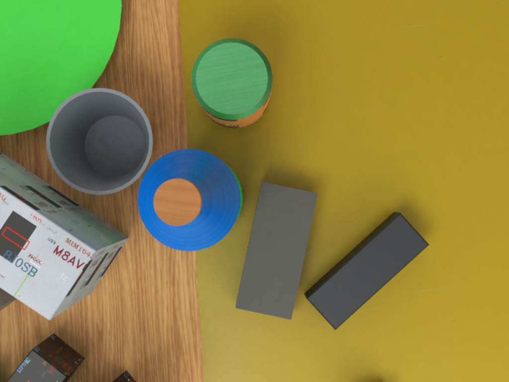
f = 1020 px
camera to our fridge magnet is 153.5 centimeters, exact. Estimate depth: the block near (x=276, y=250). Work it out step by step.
Actual size ≈ 5.1 cm
Edges: (248, 244), (304, 256)
Size in pixels = sqrt((304 - 248)^2 + (256 - 244)^2) = 57 px
Distance = focal length * actual size / size in pixels = 1020 * 5.1 / 57 = 91.3 cm
